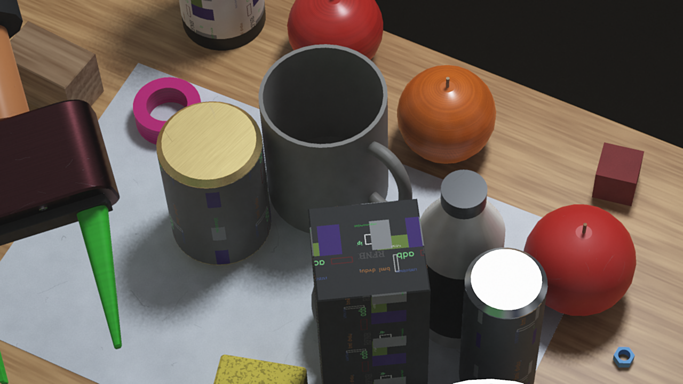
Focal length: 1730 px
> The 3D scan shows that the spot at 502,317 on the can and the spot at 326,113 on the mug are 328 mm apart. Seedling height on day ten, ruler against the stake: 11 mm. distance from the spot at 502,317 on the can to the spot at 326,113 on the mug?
328 mm
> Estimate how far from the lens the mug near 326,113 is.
1543 mm
